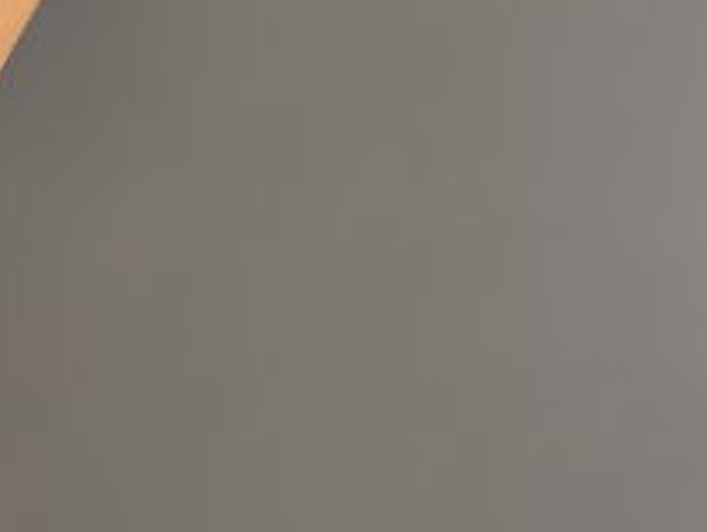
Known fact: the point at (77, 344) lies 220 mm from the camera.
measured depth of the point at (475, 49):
209 mm.
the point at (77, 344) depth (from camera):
220 mm.
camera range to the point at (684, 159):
207 mm.
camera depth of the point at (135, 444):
221 mm.
